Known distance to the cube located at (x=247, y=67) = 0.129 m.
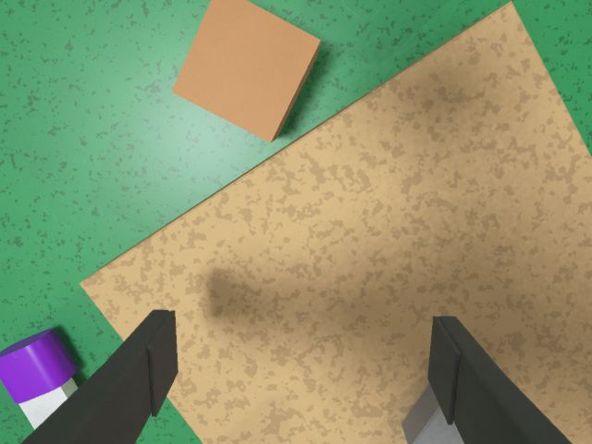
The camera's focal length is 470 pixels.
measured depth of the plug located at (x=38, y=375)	0.168 m.
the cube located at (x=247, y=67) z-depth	0.129 m.
